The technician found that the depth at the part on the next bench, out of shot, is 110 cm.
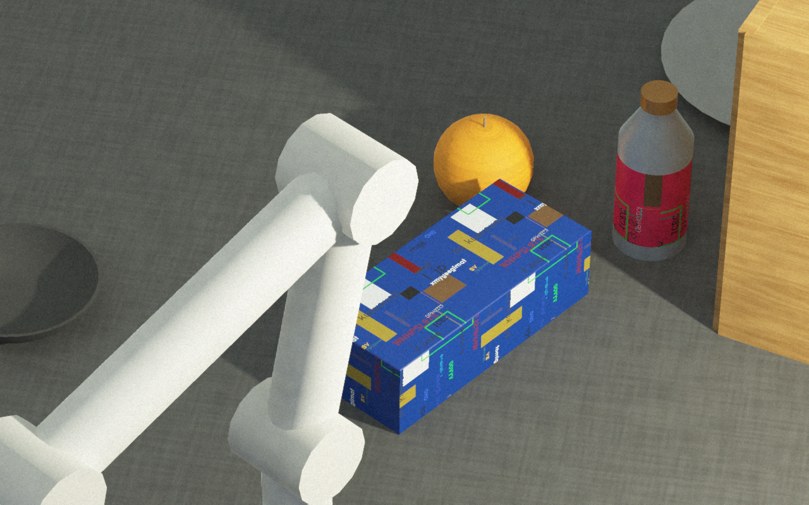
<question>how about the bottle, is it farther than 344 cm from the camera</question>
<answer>No</answer>
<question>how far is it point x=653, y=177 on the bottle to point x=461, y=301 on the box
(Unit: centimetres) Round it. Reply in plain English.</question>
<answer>The vector from point x=653, y=177 on the bottle to point x=461, y=301 on the box has a length of 21 cm.</answer>
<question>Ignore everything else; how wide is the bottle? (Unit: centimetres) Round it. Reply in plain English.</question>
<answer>Width-wise, the bottle comes in at 6 cm.</answer>
